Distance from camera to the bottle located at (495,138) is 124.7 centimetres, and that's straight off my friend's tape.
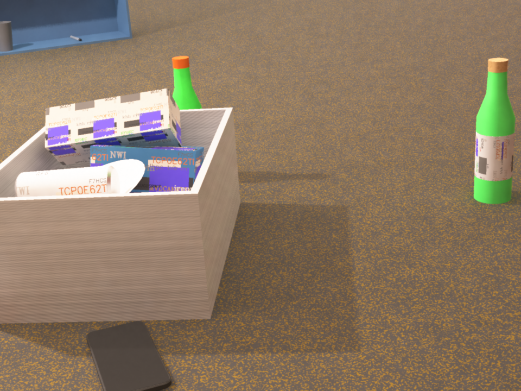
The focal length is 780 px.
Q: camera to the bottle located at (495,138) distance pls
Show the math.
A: Distance from the camera ≈ 124.7 cm (given)
Answer: 124.7 cm
